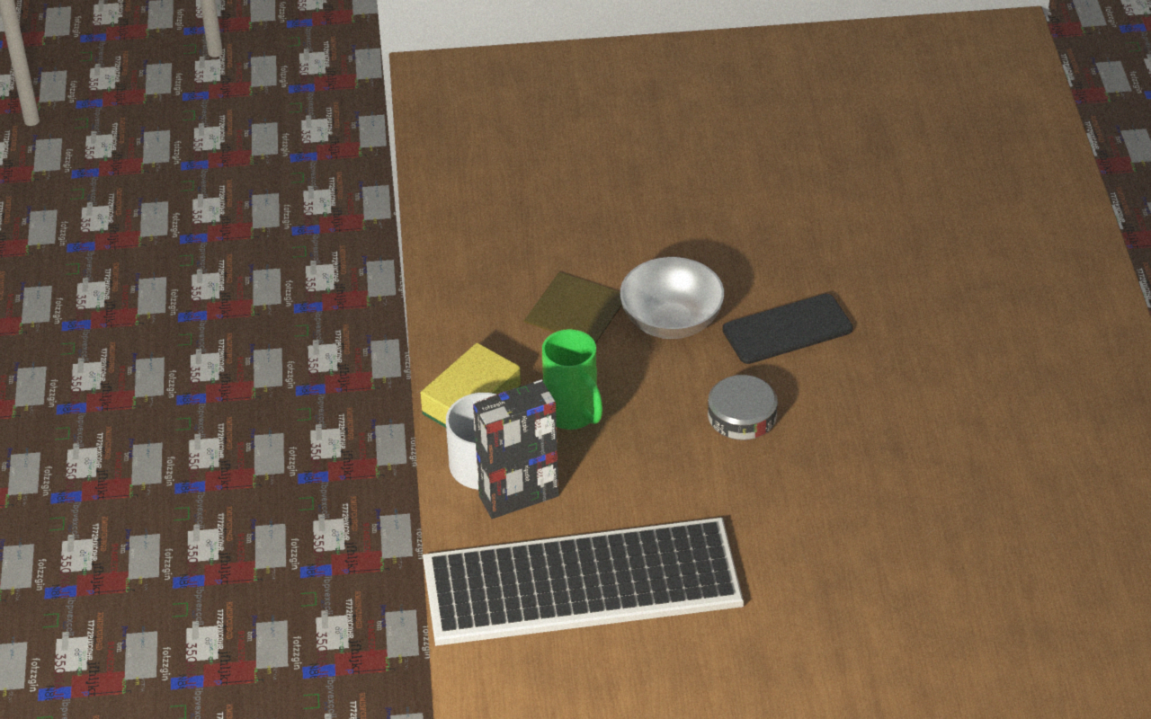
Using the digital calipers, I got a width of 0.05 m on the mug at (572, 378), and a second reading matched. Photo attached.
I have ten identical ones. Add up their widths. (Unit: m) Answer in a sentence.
Going by the figure you gave, it's 0.5 m.
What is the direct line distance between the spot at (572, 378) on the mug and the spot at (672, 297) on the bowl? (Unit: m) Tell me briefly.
Straight line: 0.2 m.
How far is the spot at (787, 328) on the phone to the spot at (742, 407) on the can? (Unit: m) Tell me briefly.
0.13 m
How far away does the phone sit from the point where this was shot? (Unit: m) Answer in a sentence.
It's 2.5 m away.
